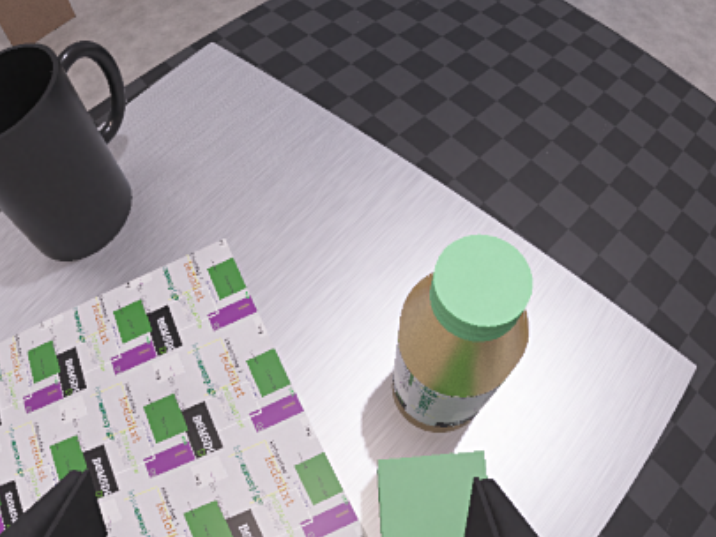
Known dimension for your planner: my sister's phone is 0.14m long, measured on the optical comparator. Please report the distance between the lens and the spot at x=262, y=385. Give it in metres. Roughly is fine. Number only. 0.27
